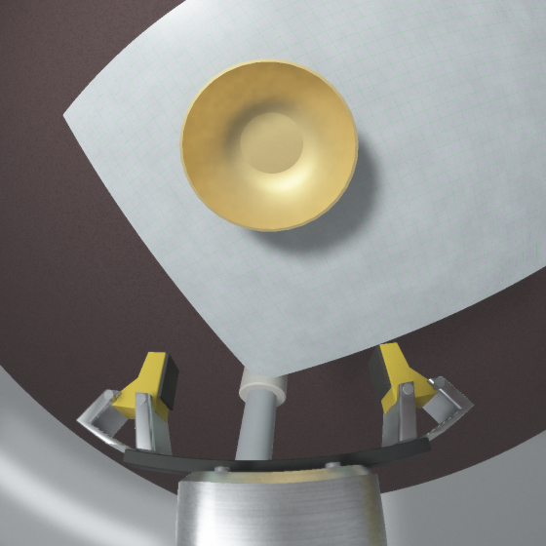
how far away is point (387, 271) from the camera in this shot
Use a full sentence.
Point (387, 271) is at a depth of 35.8 centimeters.

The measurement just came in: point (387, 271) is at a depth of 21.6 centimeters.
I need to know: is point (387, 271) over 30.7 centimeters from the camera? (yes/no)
no

